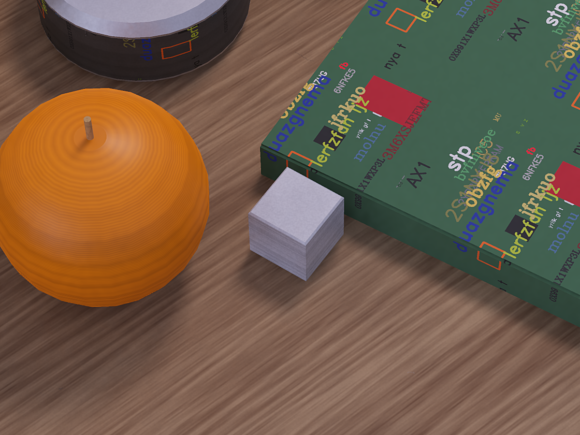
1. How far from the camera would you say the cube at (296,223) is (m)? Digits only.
0.713
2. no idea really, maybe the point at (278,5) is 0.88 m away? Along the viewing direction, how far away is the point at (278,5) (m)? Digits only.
0.803
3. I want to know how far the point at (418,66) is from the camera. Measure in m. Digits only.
0.761
